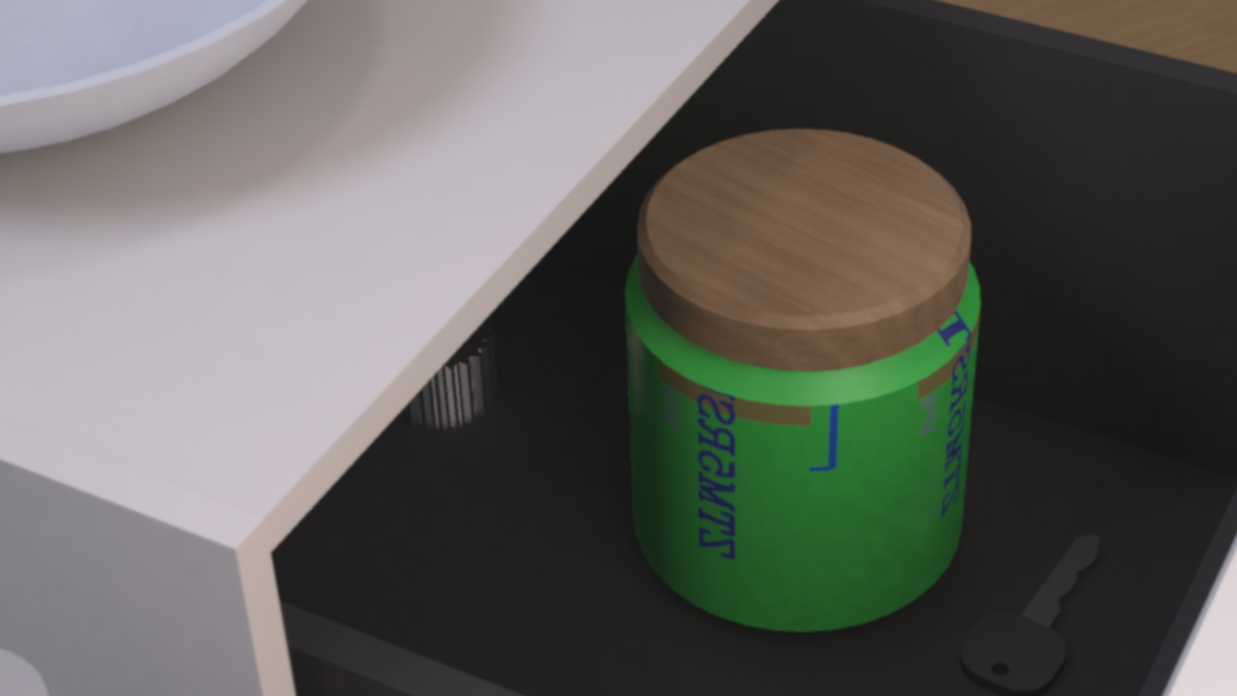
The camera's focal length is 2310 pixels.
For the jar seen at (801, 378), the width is 3 inches.
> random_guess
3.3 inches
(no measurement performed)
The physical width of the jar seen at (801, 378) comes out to 3 inches.
